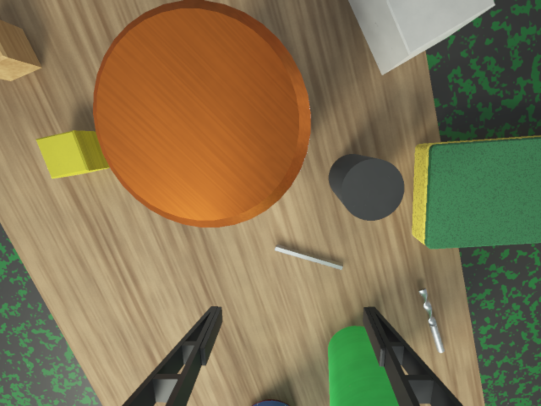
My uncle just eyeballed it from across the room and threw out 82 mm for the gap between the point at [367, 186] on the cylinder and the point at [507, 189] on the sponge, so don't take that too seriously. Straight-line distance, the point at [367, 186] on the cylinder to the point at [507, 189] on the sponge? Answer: around 103 mm
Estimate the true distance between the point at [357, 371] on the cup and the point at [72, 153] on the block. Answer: around 236 mm
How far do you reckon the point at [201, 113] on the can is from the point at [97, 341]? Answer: around 254 mm
